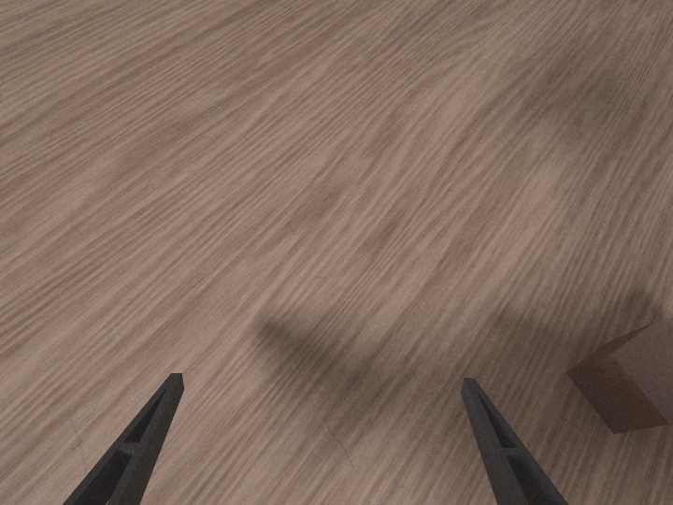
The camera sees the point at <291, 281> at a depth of 194 mm.
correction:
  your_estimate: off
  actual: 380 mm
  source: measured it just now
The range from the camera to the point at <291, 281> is 380 mm.
